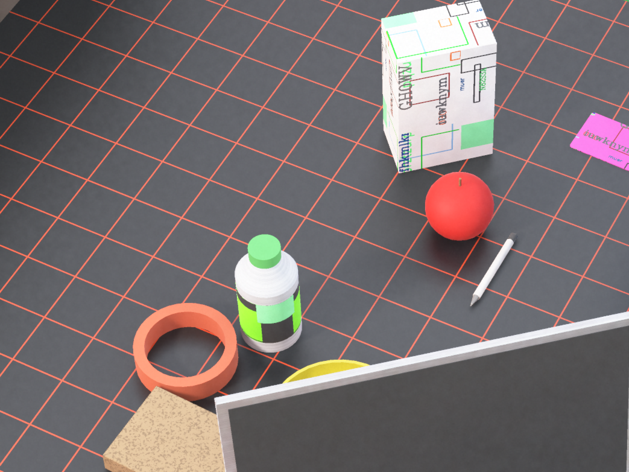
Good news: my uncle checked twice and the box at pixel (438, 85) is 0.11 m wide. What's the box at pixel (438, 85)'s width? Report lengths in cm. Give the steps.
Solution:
Actual size = 11.0 cm, as given
There's nothing to calculate: the width is 11.0 cm.
